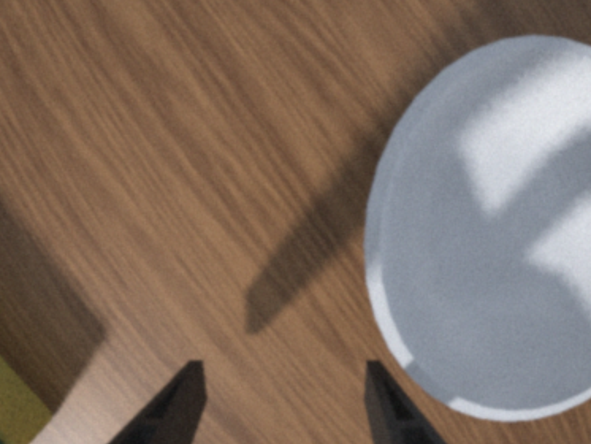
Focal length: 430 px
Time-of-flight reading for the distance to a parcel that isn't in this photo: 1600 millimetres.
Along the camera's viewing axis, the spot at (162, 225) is 111 millimetres out.
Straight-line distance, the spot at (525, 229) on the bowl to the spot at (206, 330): 92 millimetres.
